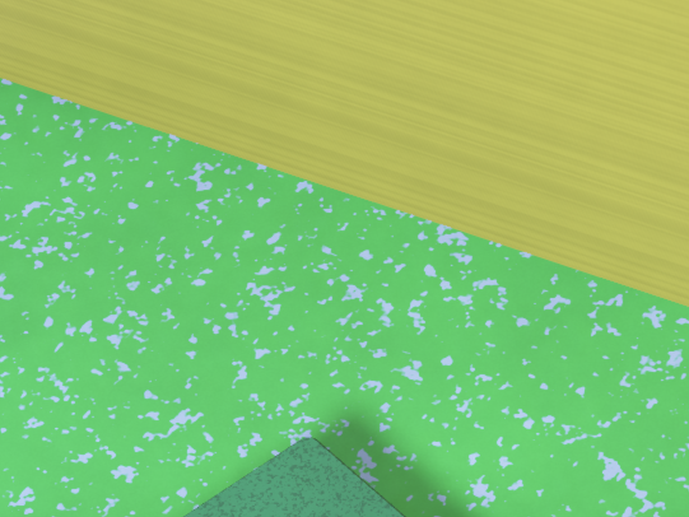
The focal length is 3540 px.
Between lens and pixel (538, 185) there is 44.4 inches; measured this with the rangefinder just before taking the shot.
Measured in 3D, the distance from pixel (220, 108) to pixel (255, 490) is 7.5 inches.
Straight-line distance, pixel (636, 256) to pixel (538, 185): 1.5 inches.
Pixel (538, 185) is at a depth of 44.4 inches.
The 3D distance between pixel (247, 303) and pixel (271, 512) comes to 5.2 inches.
